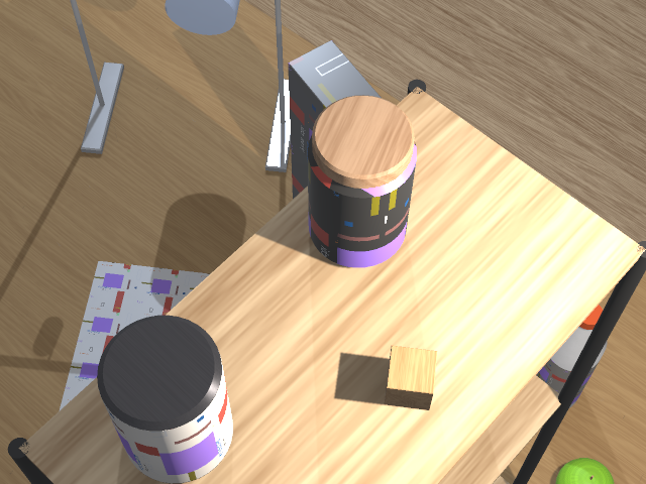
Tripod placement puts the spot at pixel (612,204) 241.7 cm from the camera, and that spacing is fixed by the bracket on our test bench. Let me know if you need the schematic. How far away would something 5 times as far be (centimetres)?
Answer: It works out to 1208.5 cm.
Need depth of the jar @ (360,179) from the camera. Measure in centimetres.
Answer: Depth: 70.3 cm.
